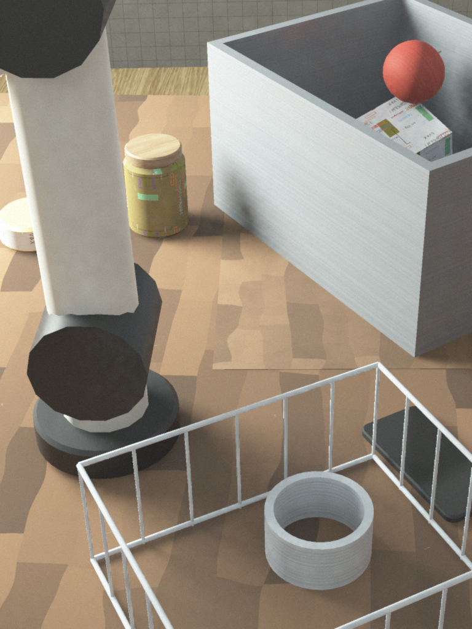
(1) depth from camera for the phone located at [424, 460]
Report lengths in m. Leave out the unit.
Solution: 1.042
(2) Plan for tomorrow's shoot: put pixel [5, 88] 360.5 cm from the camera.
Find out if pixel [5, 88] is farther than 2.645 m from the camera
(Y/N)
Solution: Y
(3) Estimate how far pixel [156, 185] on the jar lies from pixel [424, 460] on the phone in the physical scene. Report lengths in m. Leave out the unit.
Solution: 0.5
